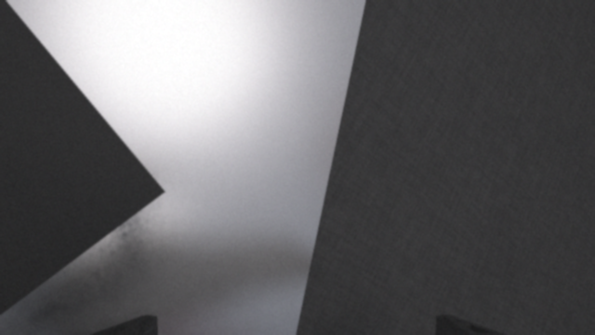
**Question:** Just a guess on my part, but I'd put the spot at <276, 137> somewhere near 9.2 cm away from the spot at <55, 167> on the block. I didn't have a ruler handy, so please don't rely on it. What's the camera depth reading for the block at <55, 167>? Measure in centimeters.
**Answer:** 7.2 cm

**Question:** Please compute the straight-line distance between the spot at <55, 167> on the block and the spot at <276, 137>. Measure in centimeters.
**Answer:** 8.6 cm

